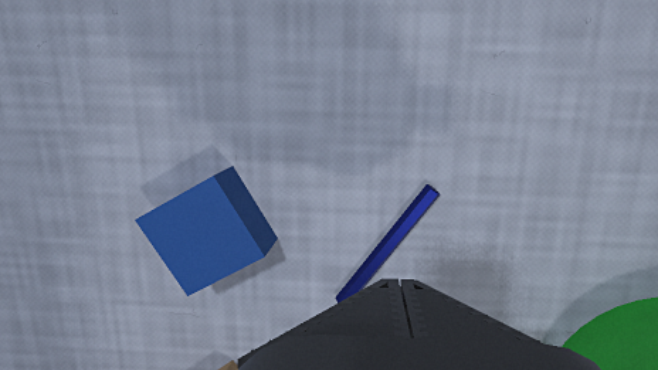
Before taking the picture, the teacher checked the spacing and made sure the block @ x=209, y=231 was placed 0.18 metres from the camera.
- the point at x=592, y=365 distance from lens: 0.06 metres
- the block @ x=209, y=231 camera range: 0.18 metres
